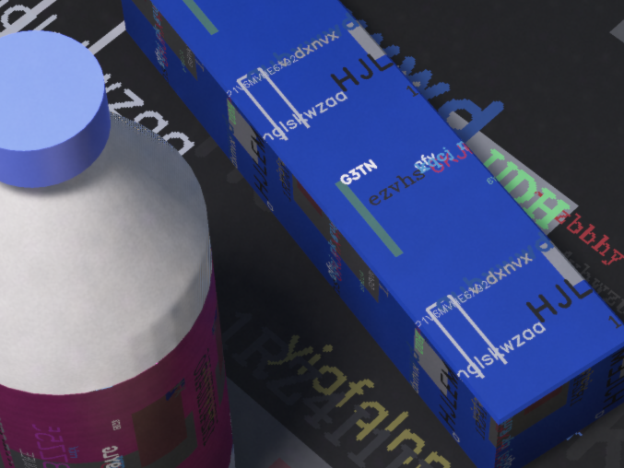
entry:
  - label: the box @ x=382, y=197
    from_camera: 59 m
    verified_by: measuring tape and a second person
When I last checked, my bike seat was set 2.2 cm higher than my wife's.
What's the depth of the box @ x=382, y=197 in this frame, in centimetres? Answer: I think there's been a mix-up: it looks like 59 cm, not 59 m.
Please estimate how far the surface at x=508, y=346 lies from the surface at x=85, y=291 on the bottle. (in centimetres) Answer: 13.9 cm
